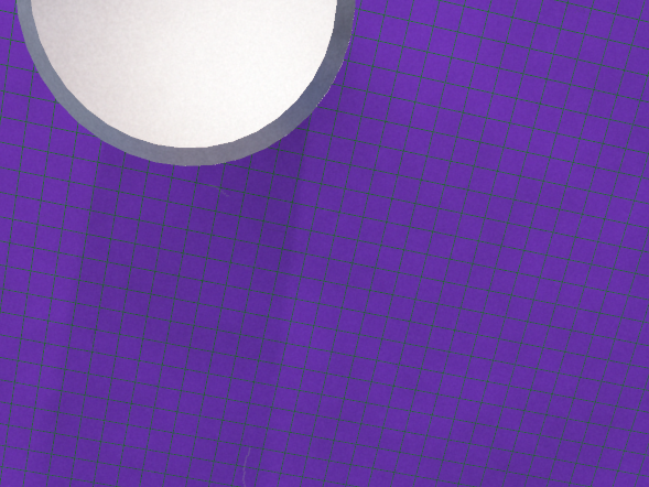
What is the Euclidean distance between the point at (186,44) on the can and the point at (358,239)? 14.5 cm
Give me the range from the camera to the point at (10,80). 25.8 cm
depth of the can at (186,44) 14.3 cm
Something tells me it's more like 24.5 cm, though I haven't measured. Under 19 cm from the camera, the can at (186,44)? Yes
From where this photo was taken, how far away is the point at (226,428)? 29 cm
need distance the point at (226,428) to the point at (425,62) 15.7 cm
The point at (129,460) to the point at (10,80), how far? 14.9 cm
